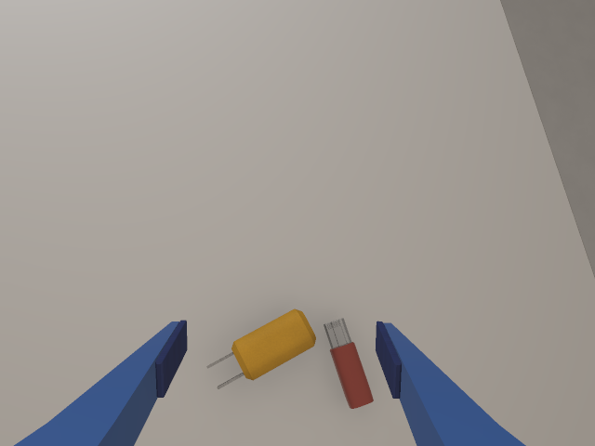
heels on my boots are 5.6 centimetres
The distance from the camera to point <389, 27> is 36.7 centimetres.
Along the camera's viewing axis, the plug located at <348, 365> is 29.5 centimetres out.
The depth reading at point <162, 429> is 28.8 centimetres.
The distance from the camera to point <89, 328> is 29.6 centimetres.
